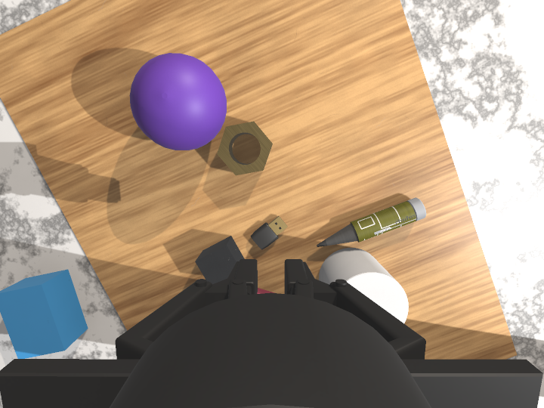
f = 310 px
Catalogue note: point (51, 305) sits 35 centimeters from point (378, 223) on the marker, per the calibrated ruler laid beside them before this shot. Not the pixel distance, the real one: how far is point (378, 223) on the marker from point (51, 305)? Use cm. 35cm
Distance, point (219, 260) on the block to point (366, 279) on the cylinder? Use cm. 14.3cm
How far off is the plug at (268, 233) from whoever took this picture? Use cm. 34cm
